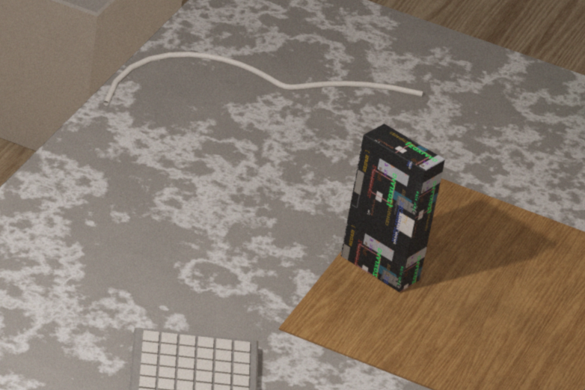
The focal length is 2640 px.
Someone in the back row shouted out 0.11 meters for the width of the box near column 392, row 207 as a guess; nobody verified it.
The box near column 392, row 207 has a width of 0.09 meters.
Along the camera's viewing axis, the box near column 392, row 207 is 2.85 meters out.
